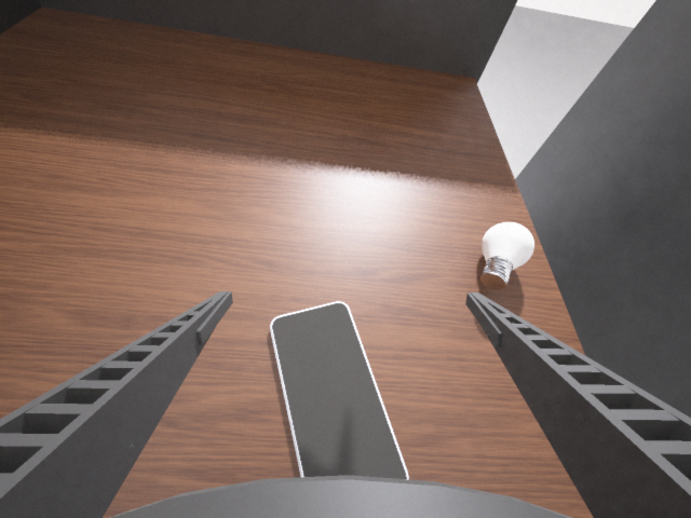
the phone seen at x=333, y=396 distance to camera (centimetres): 25
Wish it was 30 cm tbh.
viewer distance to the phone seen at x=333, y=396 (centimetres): 25
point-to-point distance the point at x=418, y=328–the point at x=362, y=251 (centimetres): 10.3
